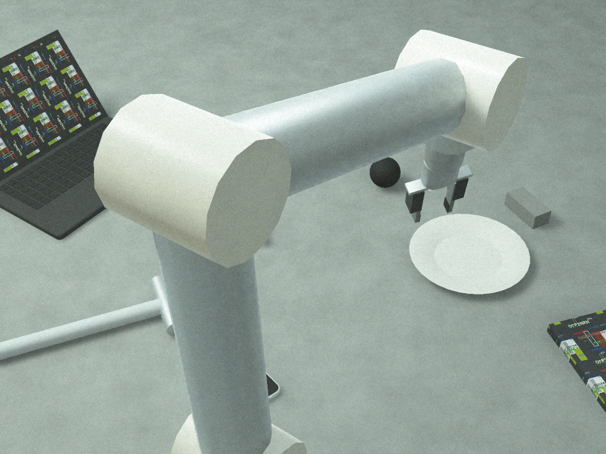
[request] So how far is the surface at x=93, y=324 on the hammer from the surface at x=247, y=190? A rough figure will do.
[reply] 68cm
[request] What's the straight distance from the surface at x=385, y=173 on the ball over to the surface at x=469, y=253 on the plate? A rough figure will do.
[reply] 22cm
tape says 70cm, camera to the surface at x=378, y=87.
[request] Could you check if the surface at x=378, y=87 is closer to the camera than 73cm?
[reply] yes
